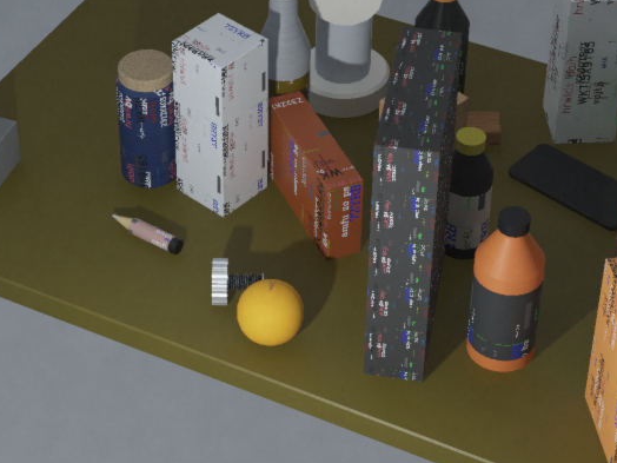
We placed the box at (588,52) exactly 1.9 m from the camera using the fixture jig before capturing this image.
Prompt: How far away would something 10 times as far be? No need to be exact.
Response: That comes to 19 m.

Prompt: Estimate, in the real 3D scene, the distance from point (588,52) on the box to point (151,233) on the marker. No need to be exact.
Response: Straight line: 0.5 m.

